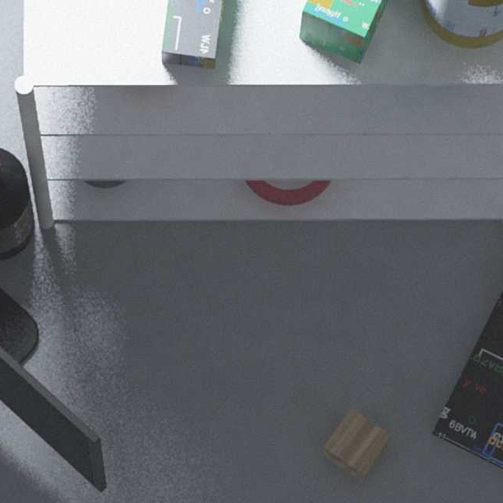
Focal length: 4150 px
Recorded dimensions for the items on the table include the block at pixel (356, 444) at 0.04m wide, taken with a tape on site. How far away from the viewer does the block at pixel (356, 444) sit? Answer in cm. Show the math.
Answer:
Real span ≈ 4.0 cm (as stated)
Endpoints: (335, 429), (376, 458)
Apparent span = √((376 - 335)² + (458 - 429)²) = 50 px
Depth = focal length × real span / apparent span = 4150 × 4.0 / 50 = 332.0 cm
